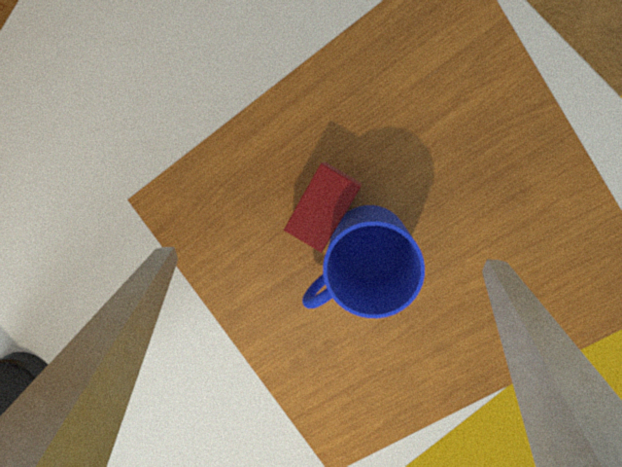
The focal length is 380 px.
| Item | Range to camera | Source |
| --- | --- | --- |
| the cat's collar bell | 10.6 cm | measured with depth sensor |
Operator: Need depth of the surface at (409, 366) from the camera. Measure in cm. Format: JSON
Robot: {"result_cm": 42.1}
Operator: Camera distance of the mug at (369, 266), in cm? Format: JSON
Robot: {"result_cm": 40}
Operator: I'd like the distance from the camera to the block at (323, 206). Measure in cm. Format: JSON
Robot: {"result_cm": 34.1}
